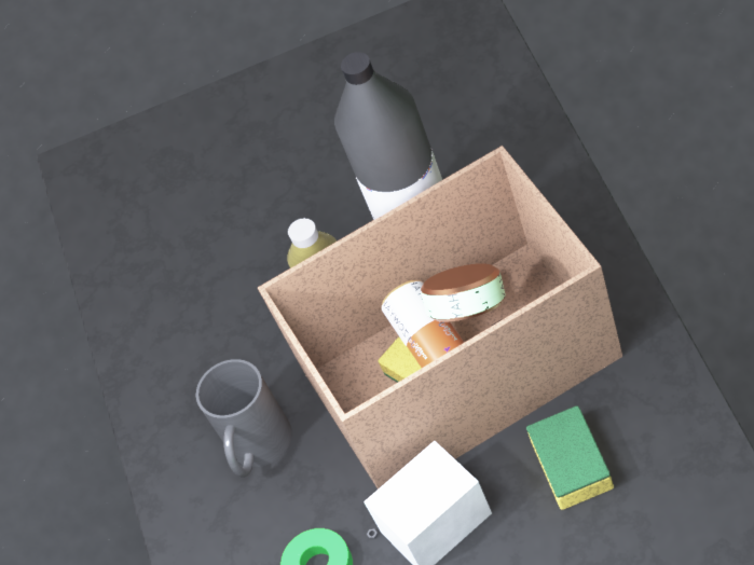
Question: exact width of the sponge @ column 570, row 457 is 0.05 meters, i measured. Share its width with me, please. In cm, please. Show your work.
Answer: Physical span = 5.0 cm (your figure)
No estimate is needed, so the answer is 5.0 cm.
